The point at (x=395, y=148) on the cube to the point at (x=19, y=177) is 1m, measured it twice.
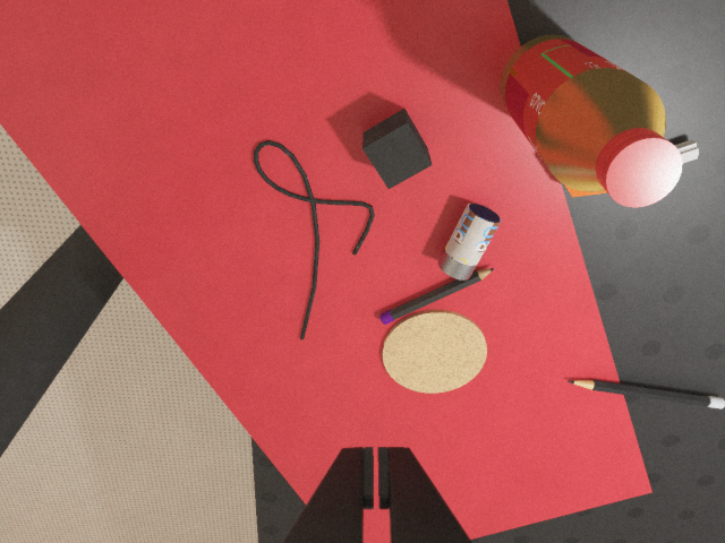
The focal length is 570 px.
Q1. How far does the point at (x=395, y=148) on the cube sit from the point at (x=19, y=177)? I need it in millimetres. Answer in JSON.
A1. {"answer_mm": 1000}

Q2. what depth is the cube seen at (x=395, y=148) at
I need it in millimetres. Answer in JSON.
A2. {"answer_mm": 349}

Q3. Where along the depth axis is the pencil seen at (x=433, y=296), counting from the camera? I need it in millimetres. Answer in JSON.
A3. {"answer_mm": 434}

